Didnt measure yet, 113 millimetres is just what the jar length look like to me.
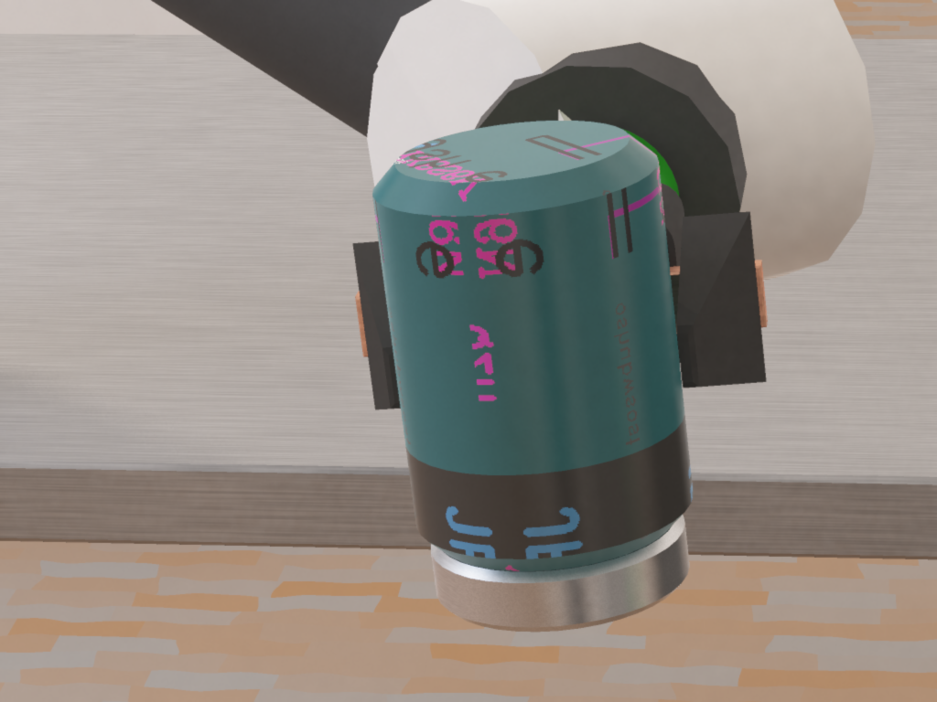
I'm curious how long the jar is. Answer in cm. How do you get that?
Distance from the camera ≈ 73.0 cm
Edges: (509, 123), (568, 629)
Apparent size = √((568 − 509)² + (629 − 123)²) = 509 px
Focal length ≈ 3130 px
Actual size = distance from the camera × apparent size / focal length = 73.0 × 509 / 3130 = 11.9 cm
